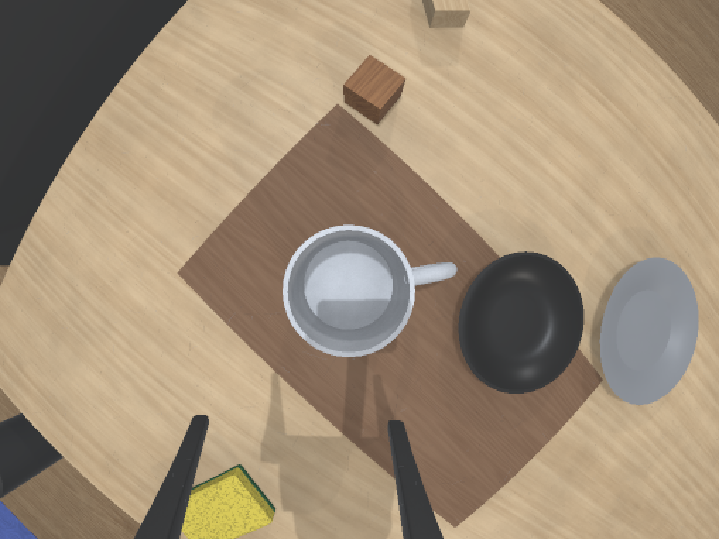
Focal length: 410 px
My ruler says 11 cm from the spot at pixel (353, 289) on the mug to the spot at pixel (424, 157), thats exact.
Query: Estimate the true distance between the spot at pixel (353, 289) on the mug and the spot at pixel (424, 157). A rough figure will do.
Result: 11 cm.
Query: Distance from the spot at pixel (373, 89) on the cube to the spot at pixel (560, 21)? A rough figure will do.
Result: 21 cm.
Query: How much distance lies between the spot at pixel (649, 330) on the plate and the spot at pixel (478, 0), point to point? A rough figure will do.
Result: 32 cm.
